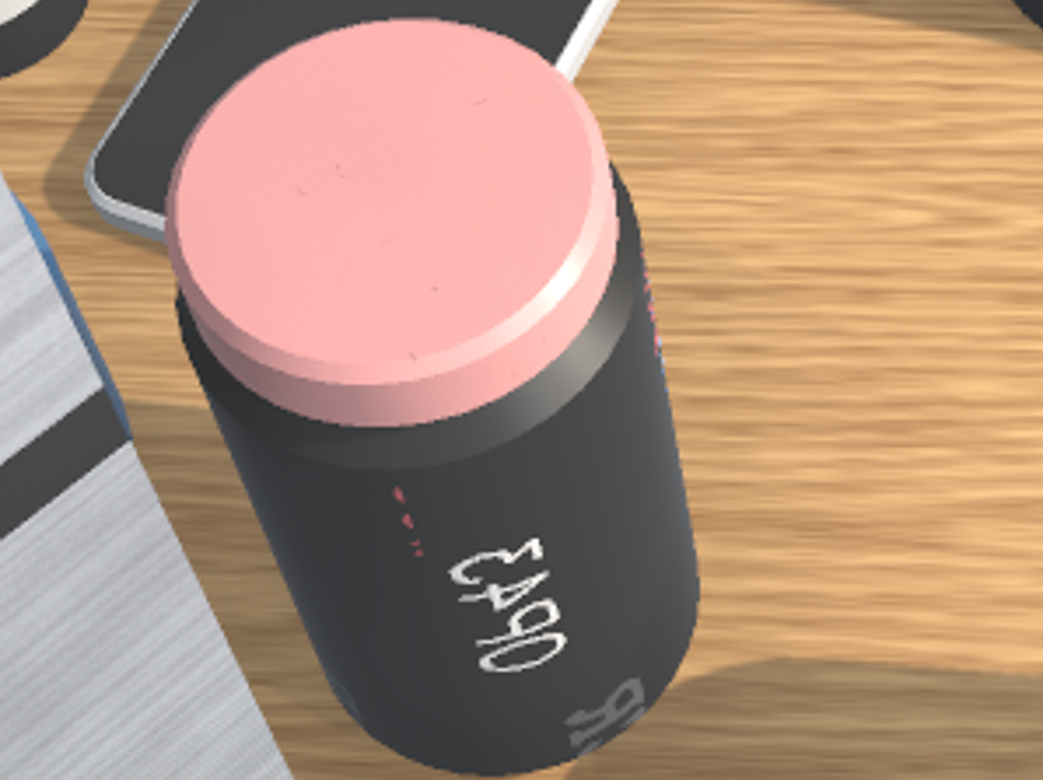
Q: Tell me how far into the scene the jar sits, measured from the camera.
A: Its depth is about 399 millimeters.
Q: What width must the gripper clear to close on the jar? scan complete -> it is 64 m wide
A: Roughly 64 millimeters. The 64 m figure must have the wrong number or unit.
